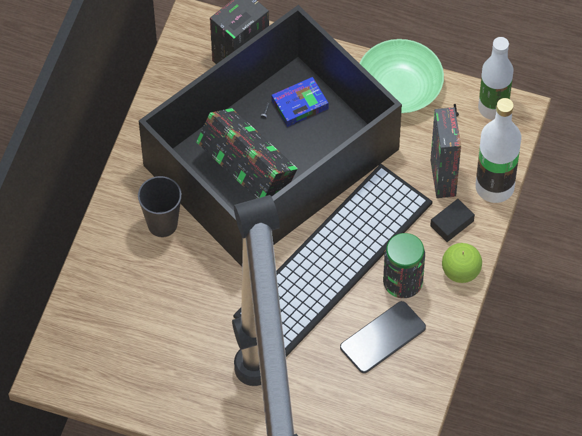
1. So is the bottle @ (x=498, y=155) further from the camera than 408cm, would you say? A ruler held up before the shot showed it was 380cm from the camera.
nope
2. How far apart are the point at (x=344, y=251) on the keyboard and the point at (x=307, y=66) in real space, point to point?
33cm
